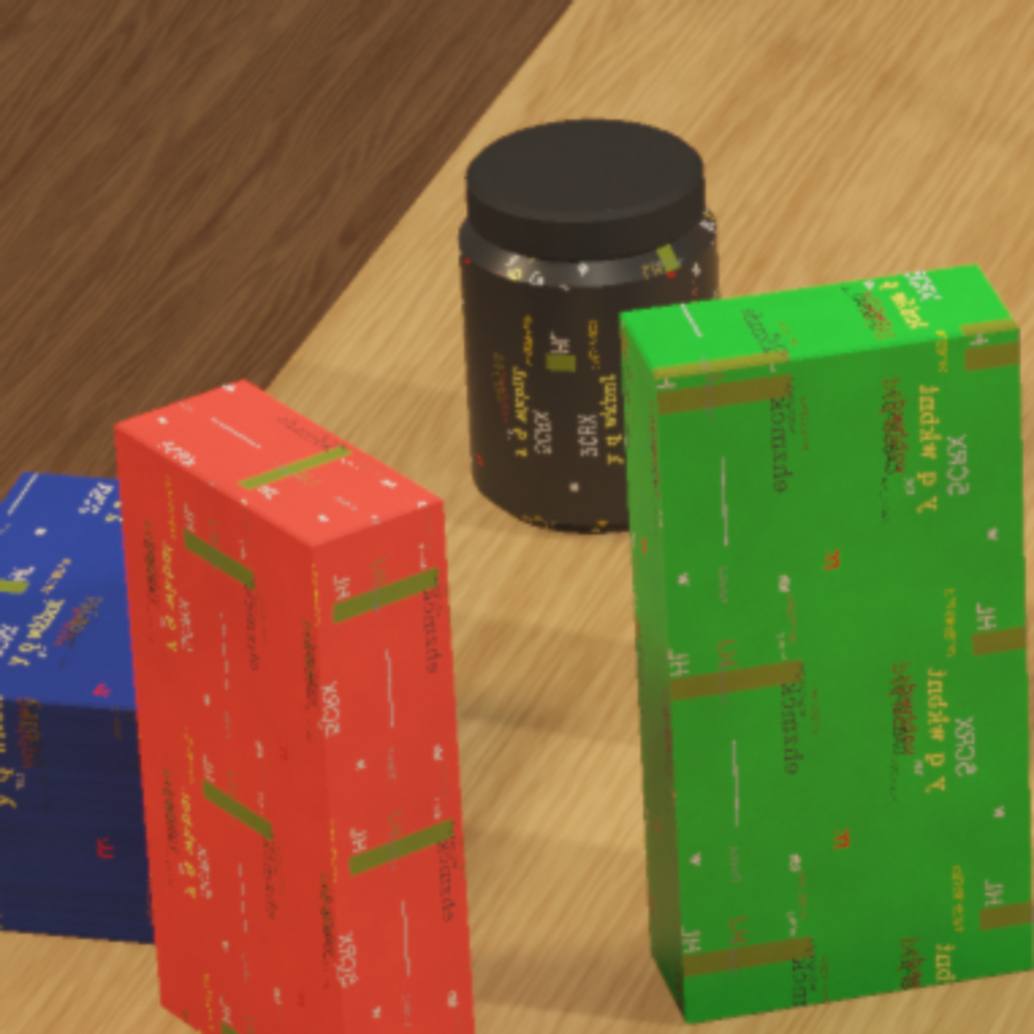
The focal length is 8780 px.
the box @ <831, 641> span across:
0.1 m.
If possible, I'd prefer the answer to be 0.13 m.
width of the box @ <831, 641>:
0.1 m.
